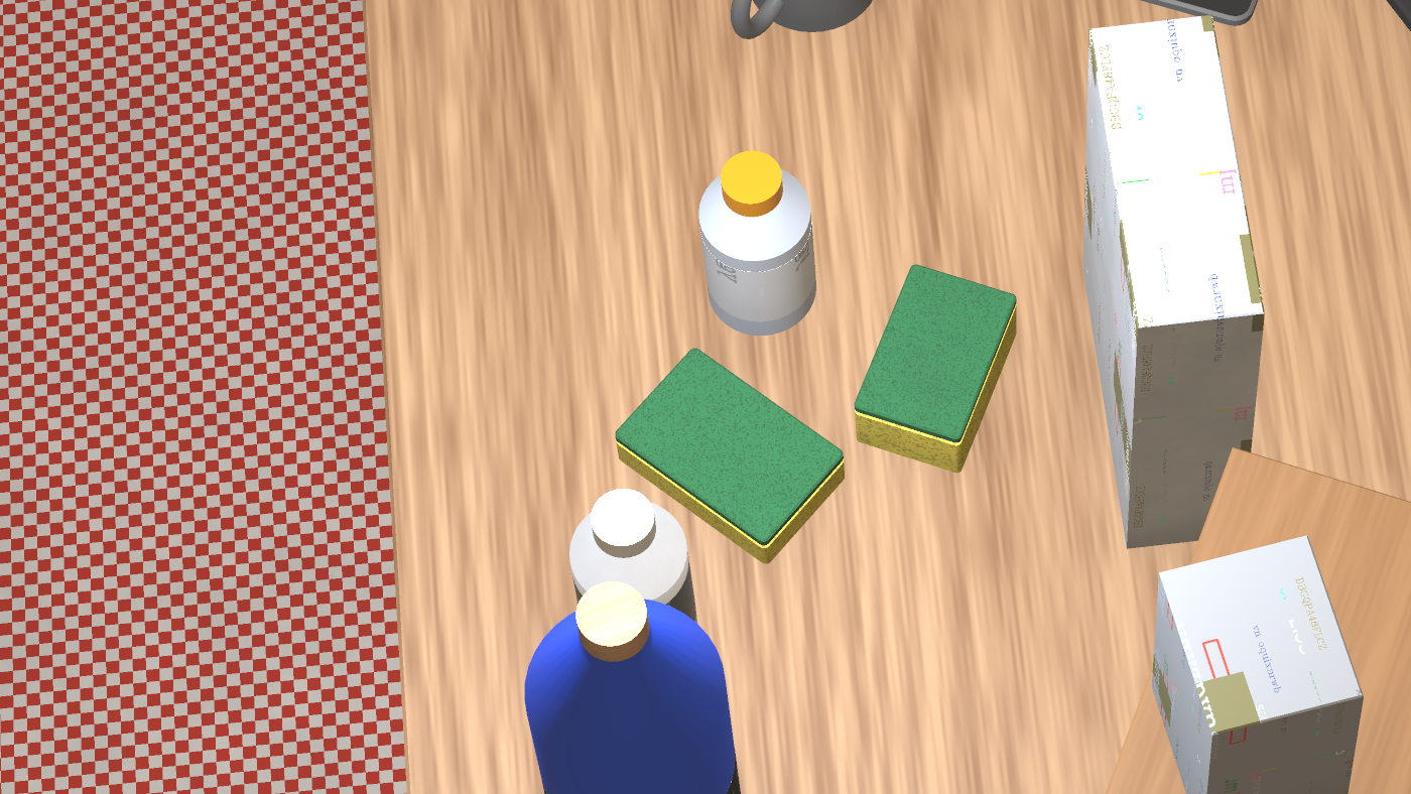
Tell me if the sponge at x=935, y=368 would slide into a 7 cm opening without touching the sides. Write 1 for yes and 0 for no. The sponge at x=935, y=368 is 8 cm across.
0
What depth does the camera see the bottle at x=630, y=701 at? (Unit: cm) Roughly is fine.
265 cm
